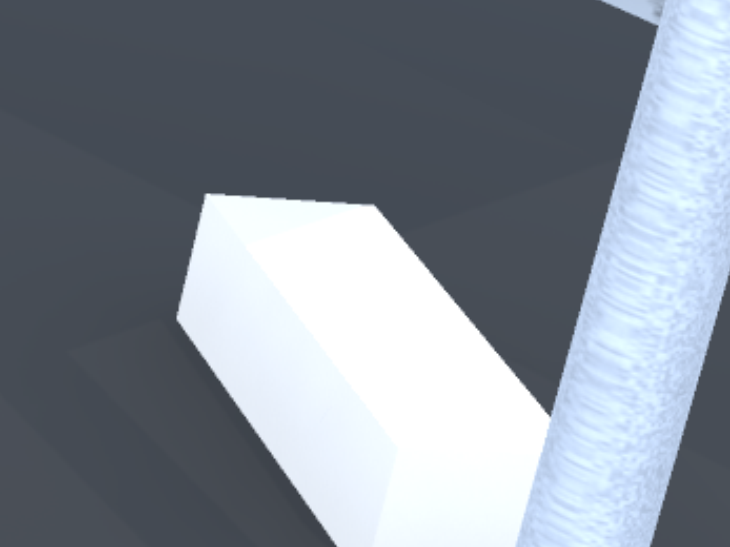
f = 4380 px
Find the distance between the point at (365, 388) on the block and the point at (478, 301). Close to 10 cm.
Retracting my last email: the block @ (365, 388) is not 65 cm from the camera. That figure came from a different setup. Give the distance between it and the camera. It's about 62.9 cm away.
